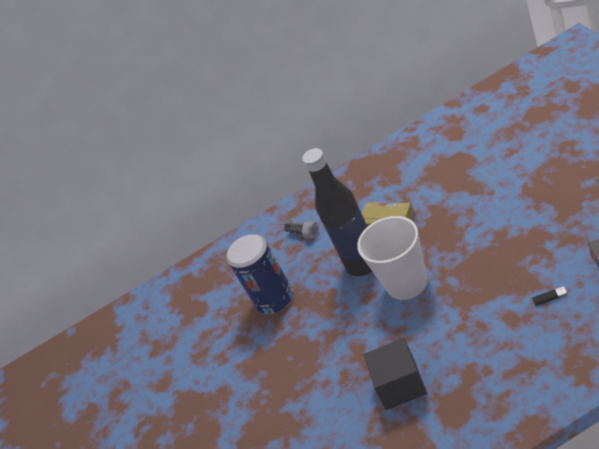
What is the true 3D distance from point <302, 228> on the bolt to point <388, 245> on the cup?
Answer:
Around 0.2 meters.
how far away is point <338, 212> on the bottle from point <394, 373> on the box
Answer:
Around 0.3 meters.
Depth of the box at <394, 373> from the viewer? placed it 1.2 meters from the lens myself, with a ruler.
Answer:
1.2 meters.
